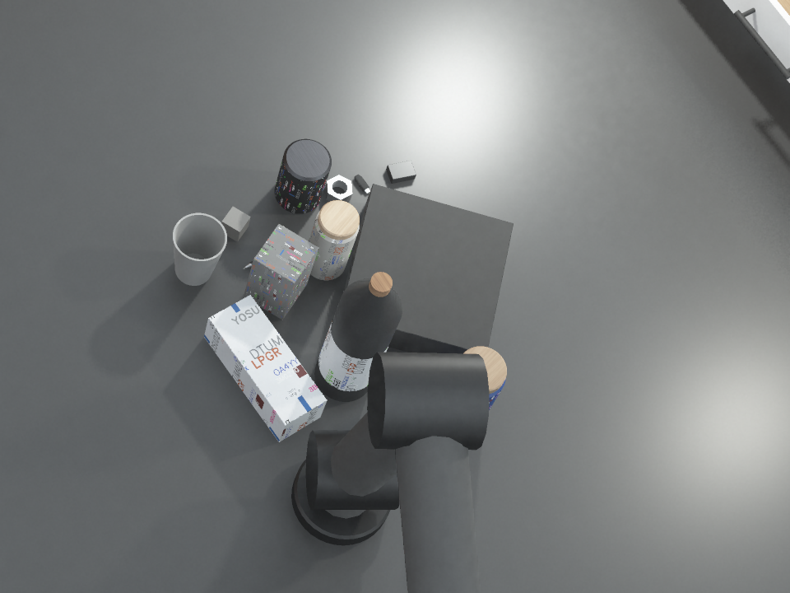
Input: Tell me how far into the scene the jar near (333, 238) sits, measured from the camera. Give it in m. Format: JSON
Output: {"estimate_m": 2.65}
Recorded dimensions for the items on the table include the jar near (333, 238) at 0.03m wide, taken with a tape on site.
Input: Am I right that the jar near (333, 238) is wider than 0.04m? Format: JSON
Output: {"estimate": false}
